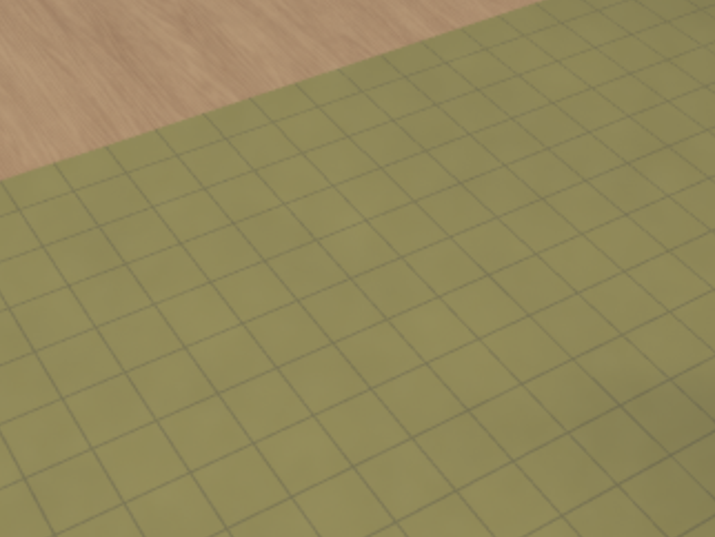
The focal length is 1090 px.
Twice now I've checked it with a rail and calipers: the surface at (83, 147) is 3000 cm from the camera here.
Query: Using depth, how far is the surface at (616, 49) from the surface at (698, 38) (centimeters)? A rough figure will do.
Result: 5 cm
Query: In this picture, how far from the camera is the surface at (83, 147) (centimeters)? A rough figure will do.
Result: I think there's been a mix-up: it looks like 195 cm, not 3000 cm.
